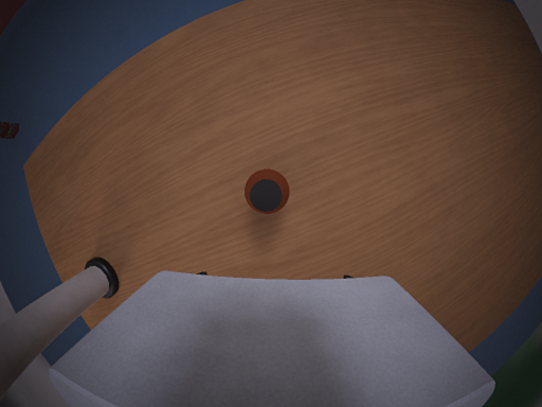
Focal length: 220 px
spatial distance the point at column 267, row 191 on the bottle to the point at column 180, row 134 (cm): 21
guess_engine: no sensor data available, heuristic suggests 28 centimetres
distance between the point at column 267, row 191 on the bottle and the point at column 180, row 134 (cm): 21
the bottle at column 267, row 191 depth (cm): 20
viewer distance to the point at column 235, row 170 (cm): 33
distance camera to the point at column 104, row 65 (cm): 108
